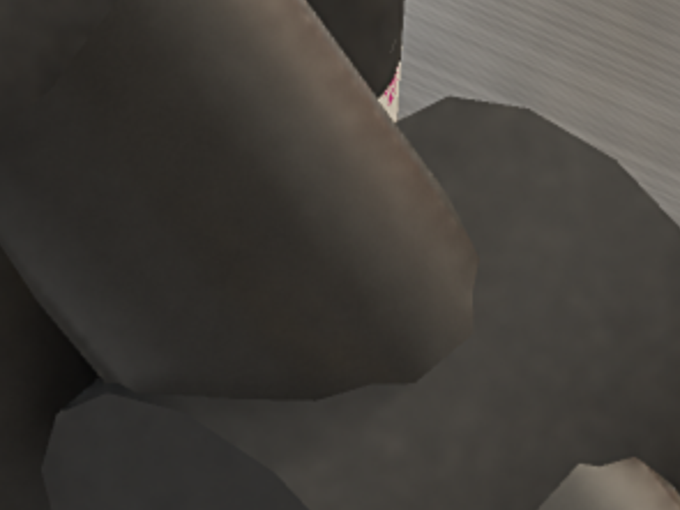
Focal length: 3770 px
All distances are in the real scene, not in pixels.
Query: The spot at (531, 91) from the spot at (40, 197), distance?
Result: 43.8 cm
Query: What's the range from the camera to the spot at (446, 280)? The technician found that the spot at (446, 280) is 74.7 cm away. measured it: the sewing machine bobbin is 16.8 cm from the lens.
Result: 74.7 cm
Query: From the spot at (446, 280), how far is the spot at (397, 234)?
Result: 1.8 cm
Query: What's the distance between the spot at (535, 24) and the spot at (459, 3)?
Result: 2.5 cm
